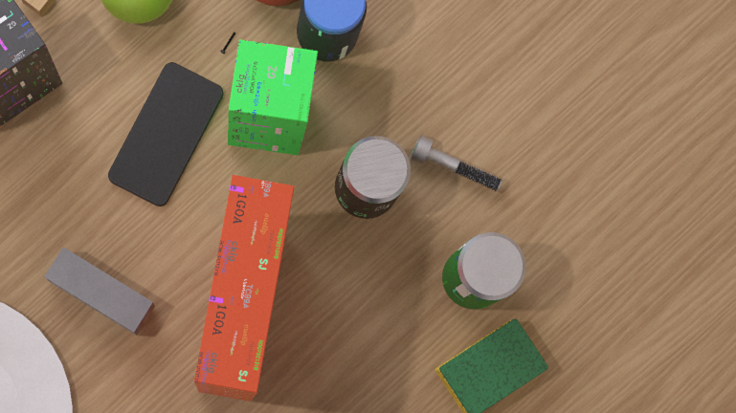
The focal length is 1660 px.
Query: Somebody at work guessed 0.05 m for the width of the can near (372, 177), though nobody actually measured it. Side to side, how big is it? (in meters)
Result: 0.06 m.
